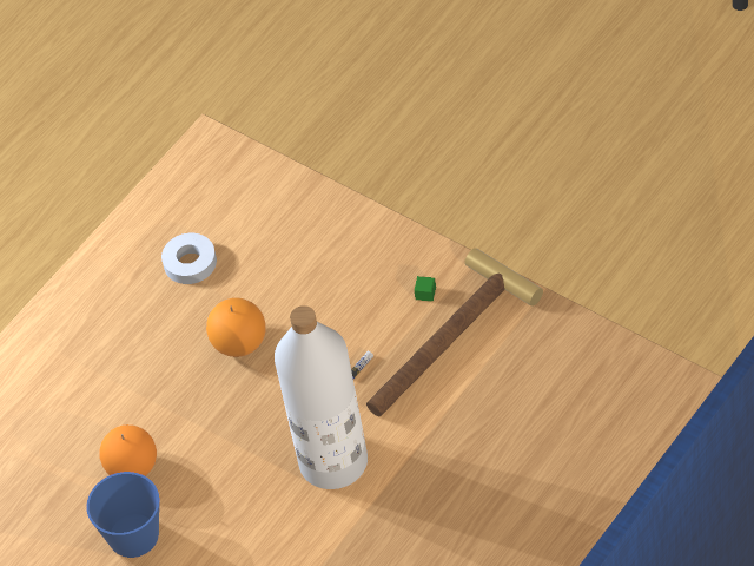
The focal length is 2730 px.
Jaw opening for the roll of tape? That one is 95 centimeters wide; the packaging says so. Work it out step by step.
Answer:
95 centimeters can't be right, so I'll go by the picture.
Depth ≈ 365.2 cm
Opposite edges: (163, 265), (213, 252)
Apparent size = √((213 − 163)² + (265 − 252)²) = 52 px
Actual size = depth × apparent size / focal length = 365.2 × 52 / 2730 = 7.0 cm
